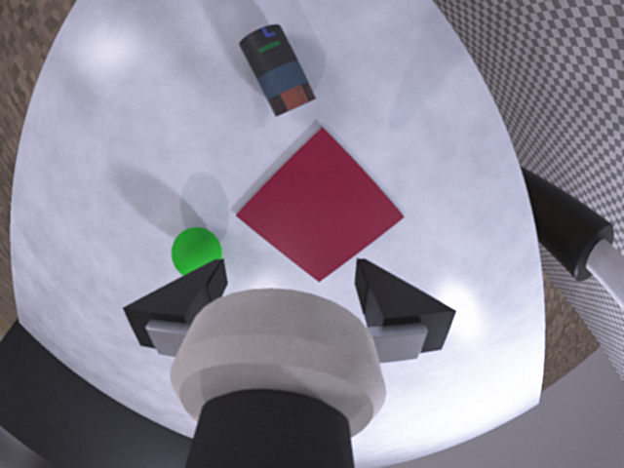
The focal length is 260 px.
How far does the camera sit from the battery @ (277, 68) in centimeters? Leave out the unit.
11.6
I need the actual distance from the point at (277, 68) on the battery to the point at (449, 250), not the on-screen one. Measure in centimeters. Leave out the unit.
19.1
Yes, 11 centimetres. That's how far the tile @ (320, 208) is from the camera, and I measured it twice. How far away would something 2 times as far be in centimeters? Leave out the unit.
22
